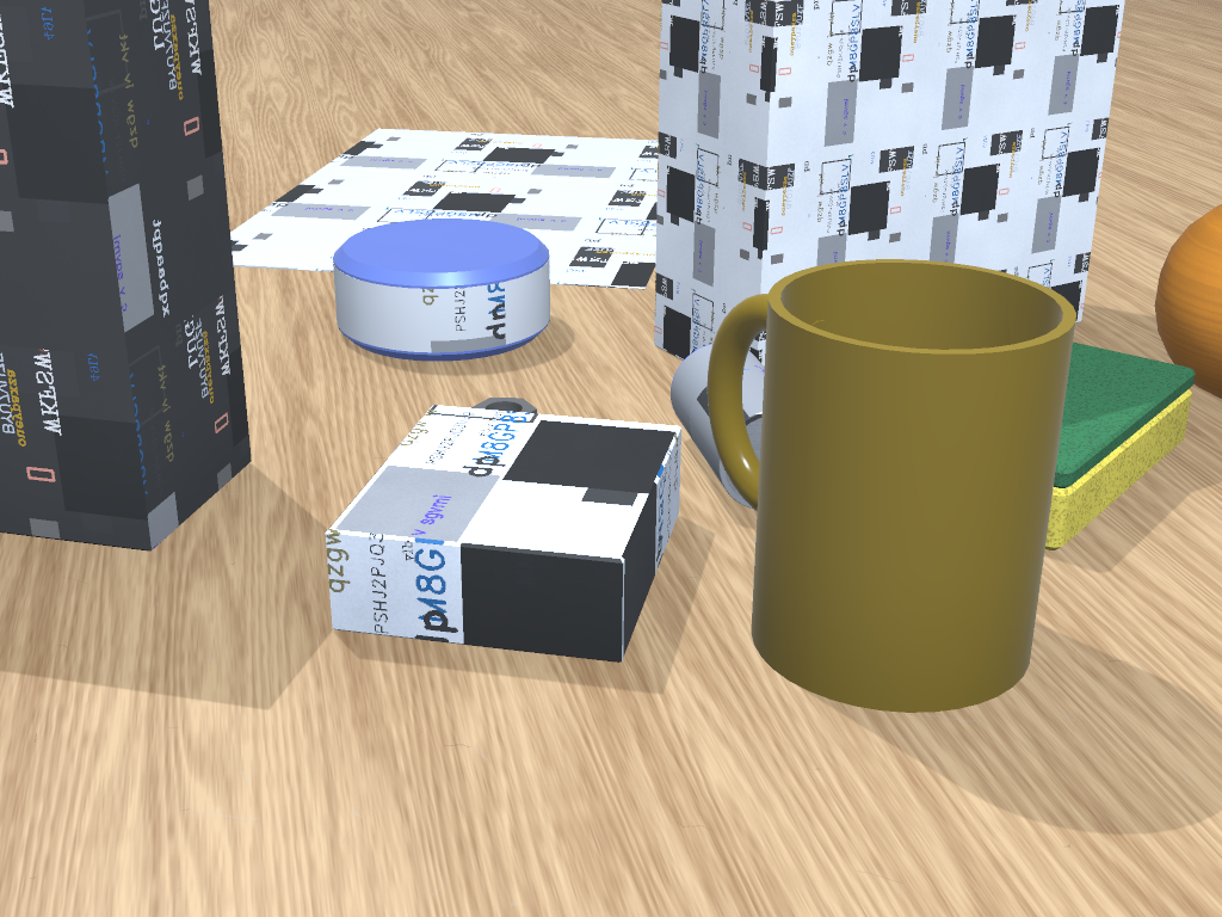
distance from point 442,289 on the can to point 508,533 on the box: 20.4 cm
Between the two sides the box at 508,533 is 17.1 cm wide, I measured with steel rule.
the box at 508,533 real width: 17.1 cm
